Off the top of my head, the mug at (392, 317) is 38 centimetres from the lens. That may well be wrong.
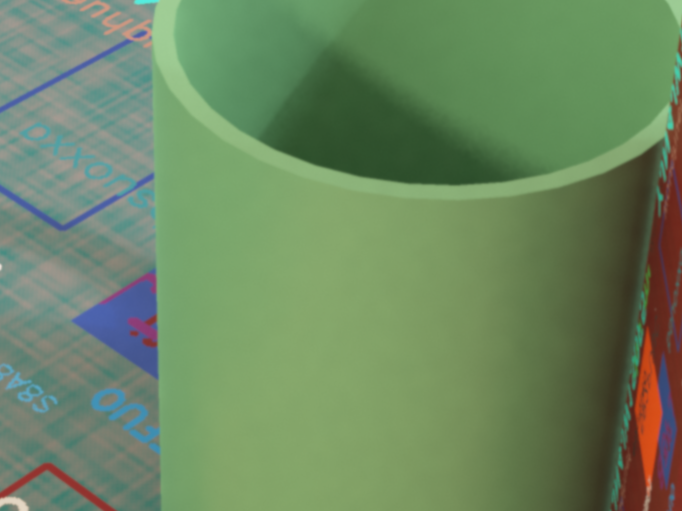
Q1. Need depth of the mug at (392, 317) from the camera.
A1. Estimated at 31.2 centimetres.

